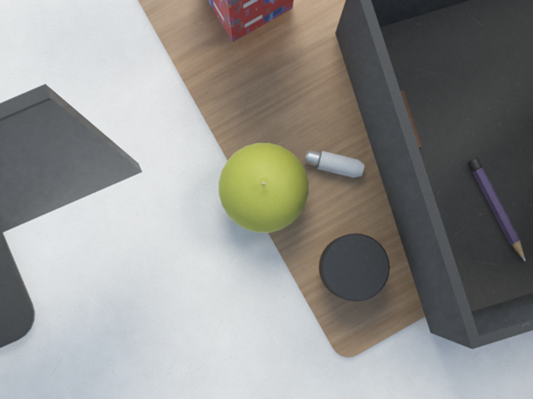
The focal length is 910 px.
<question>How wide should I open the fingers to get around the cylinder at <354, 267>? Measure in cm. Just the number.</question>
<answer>6.3</answer>
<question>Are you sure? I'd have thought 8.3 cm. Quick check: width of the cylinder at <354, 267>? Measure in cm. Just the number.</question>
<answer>6.3</answer>
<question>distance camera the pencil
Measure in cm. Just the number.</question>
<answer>85.3</answer>
